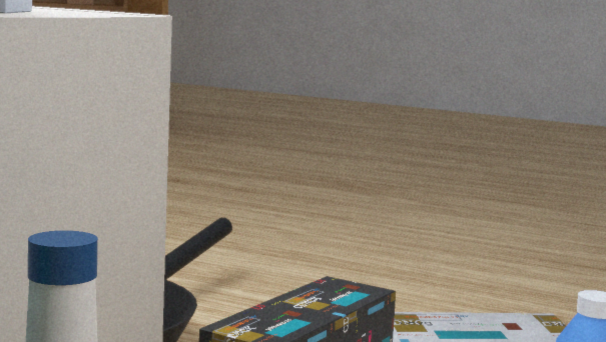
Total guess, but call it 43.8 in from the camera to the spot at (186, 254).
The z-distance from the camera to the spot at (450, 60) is 123.7 in.
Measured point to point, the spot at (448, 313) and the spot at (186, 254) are 11.6 in apart.
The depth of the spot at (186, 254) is 44.6 in.
